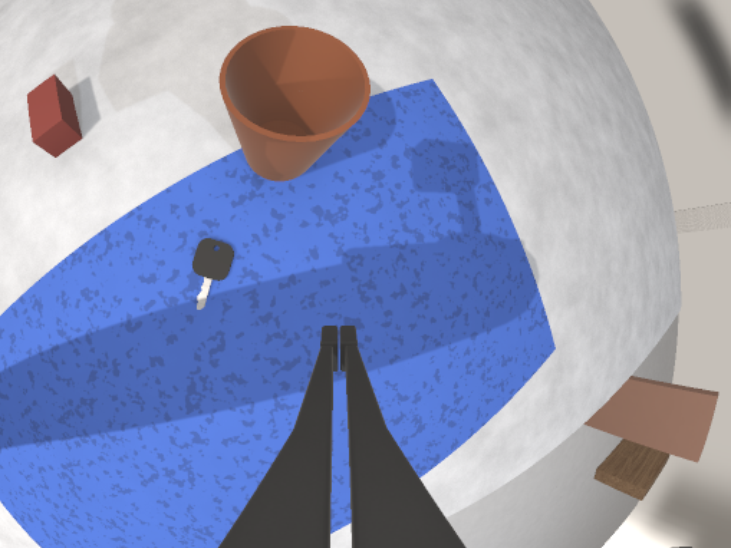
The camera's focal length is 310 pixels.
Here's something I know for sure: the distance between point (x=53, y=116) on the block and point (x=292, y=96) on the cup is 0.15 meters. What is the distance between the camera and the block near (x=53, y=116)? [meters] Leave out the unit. 0.097
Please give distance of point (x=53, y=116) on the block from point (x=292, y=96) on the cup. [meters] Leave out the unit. 0.15
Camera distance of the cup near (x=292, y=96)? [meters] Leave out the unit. 0.151
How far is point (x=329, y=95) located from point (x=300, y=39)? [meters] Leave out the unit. 0.035
